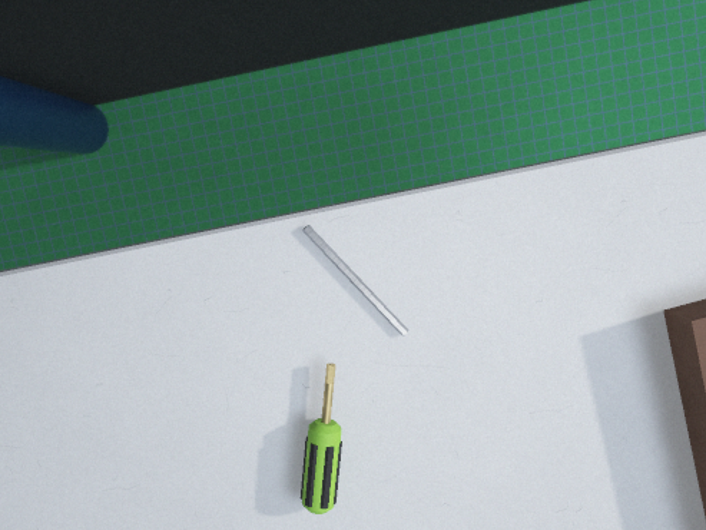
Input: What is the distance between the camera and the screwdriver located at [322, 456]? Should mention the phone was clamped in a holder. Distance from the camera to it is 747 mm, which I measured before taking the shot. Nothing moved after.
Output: 747 mm from the camera.
